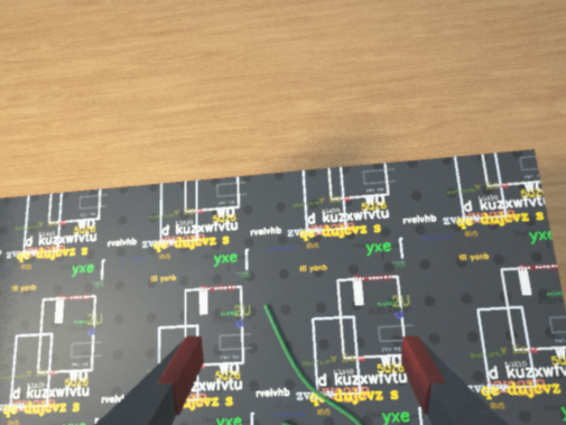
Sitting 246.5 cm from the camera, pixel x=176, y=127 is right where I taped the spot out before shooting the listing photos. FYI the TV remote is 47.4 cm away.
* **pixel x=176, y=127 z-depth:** 246.5 cm
